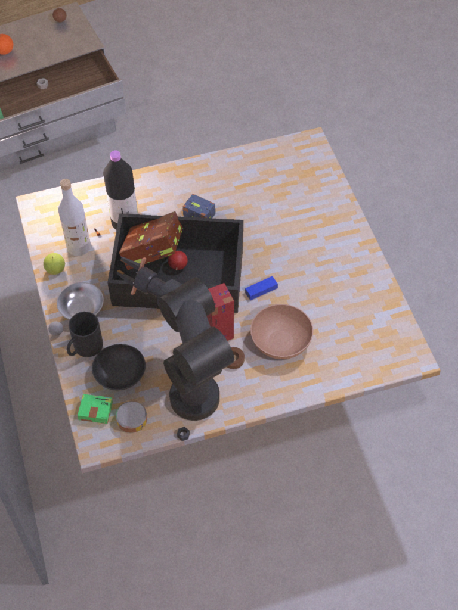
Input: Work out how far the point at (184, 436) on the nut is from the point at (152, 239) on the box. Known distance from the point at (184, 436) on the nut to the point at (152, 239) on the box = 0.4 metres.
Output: 0.4 metres
